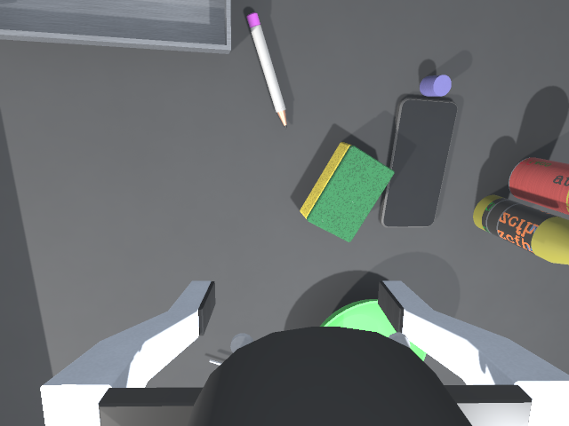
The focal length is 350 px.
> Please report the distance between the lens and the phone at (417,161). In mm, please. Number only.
398
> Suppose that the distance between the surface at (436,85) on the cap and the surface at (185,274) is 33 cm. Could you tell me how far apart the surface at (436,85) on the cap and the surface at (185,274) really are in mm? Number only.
330
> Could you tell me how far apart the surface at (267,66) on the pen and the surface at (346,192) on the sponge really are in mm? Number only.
145
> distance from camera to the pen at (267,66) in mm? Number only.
330
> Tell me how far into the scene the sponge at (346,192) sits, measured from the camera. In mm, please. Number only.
362
